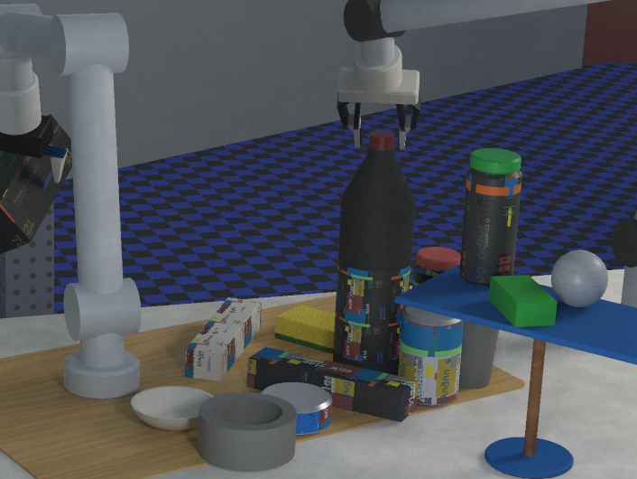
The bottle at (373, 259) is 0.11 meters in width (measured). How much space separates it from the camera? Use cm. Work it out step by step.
Actual size ≈ 11.0 cm (your figure)
Endpoints: (339, 249), (411, 254)
Size in pixels = √((411 − 339)² + (254 − 249)²) = 72 px
Focal length ≈ 1910 px
Depth = focal length × actual size / size in pixels = 1910 × 11.0 / 72 = 291.8 cm
